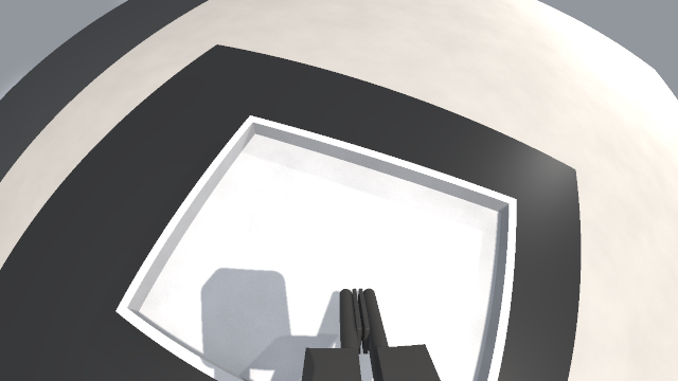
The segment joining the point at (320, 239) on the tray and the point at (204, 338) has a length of 8 cm.
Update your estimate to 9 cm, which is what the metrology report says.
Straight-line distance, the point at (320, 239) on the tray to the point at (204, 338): 9 cm.
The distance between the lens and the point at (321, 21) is 37 cm.
